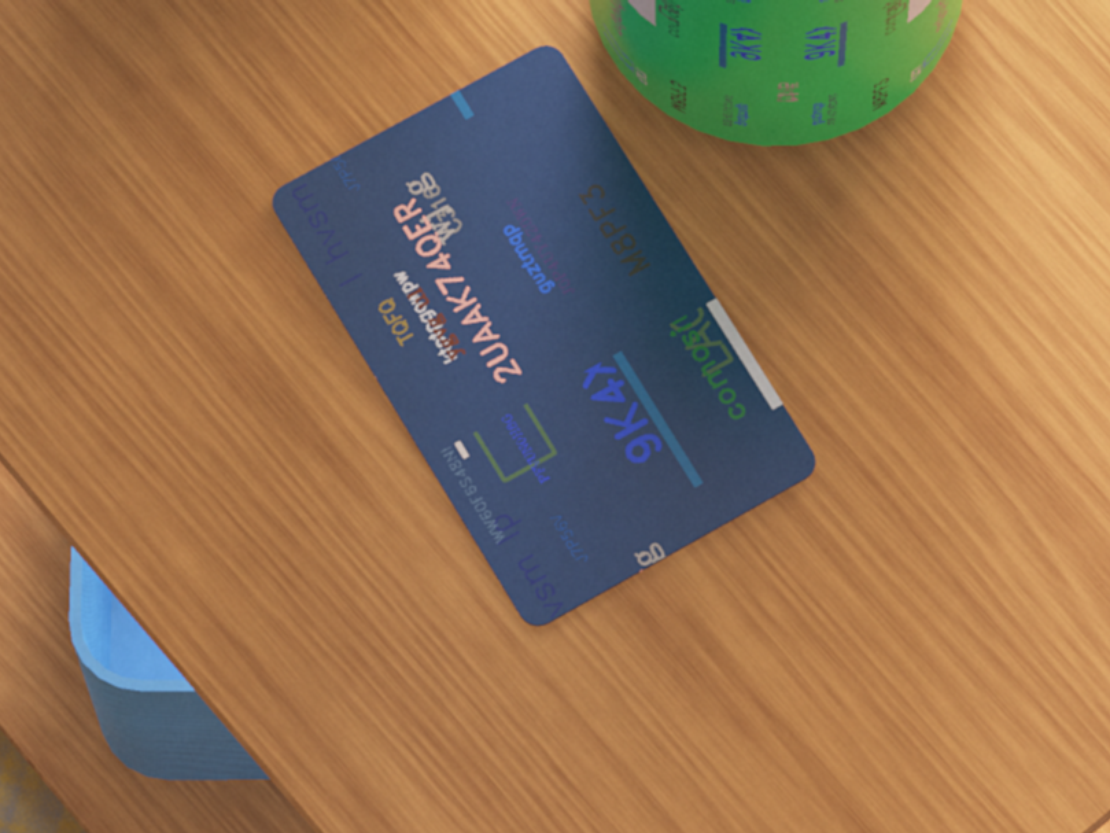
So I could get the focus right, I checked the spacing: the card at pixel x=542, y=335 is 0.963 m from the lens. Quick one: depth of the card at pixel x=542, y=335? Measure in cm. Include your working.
Depth: about 96.3 cm (as stated)
Answer: 96.3 cm
